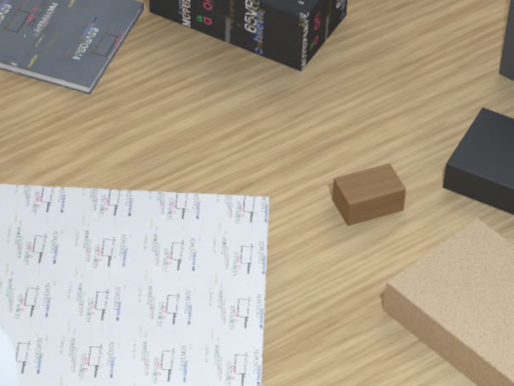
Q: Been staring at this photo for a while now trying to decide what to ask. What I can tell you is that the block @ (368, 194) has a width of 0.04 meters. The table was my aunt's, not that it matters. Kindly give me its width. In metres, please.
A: 0.04 meters
